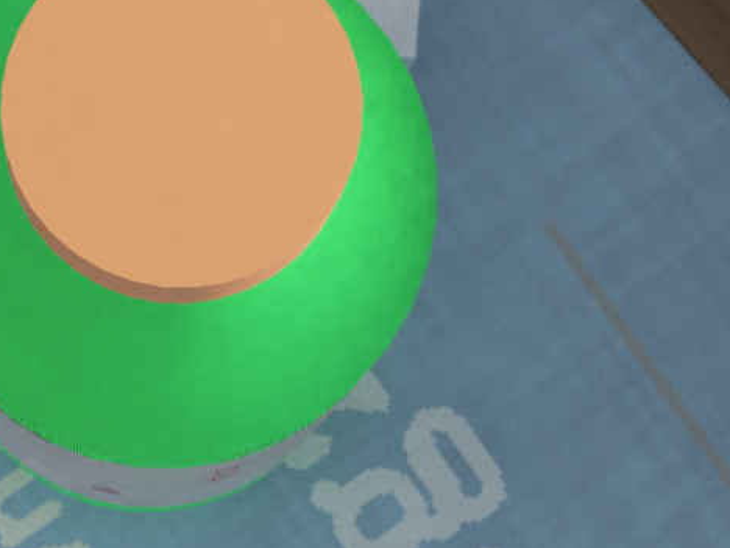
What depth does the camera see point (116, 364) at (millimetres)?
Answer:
330 millimeters.
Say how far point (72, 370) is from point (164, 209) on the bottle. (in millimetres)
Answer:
40 millimeters.
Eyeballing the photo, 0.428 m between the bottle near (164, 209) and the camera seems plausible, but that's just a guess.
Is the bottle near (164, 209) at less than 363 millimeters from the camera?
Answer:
Yep.
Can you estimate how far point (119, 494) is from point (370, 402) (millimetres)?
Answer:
55 millimeters.
